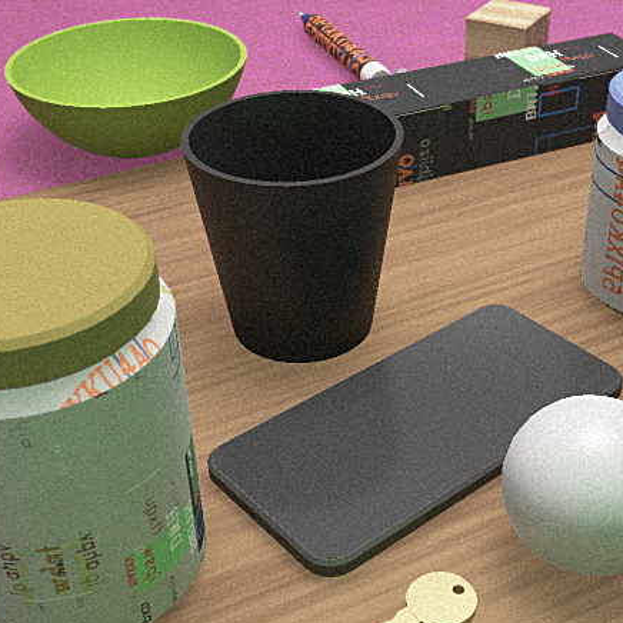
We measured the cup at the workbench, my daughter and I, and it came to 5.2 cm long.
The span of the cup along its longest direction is 5.2 cm.
